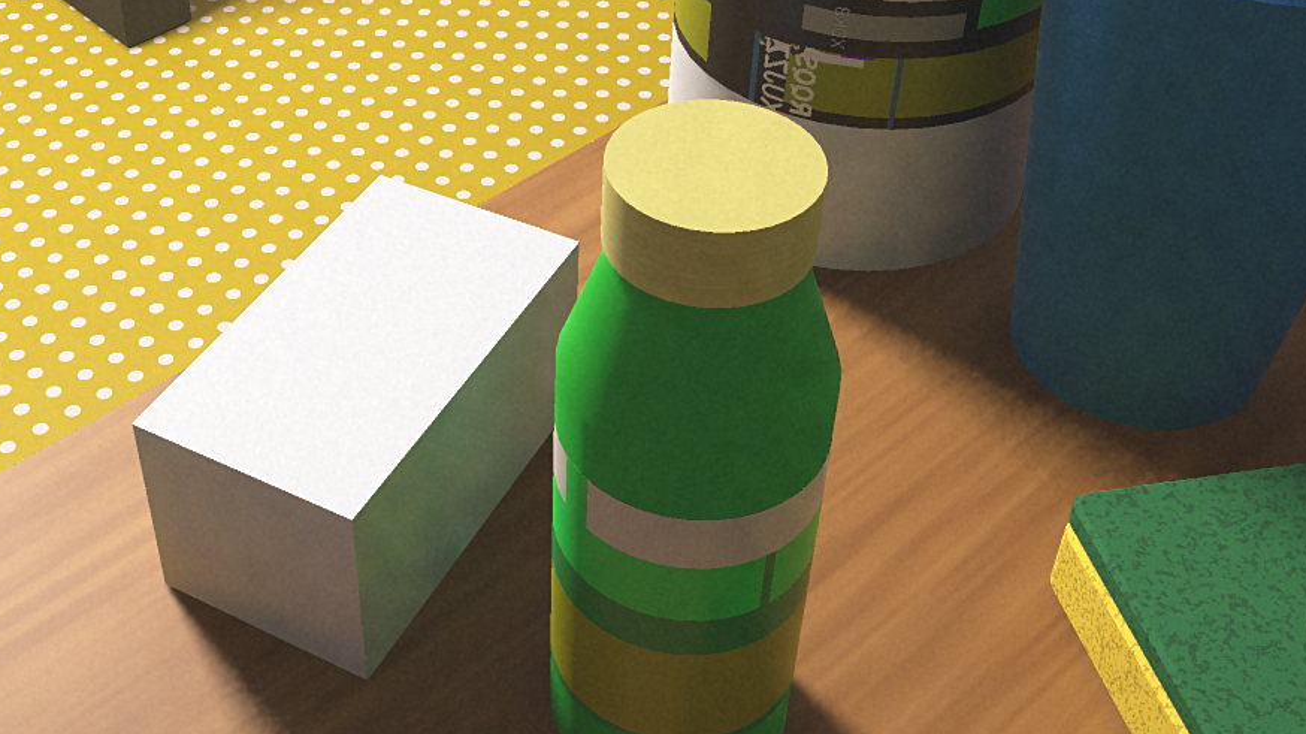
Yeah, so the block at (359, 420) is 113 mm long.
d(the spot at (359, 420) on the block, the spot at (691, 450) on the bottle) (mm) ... 97
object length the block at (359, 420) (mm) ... 113
